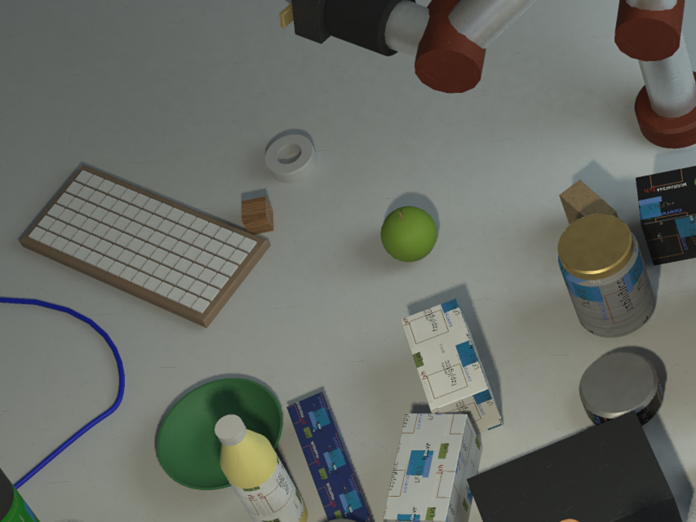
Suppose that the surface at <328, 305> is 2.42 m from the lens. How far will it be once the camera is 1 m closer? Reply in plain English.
It works out to 1.42 m.
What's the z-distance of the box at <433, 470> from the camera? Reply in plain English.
Relative to the camera, the box at <433, 470> sits at a depth of 2.19 m.
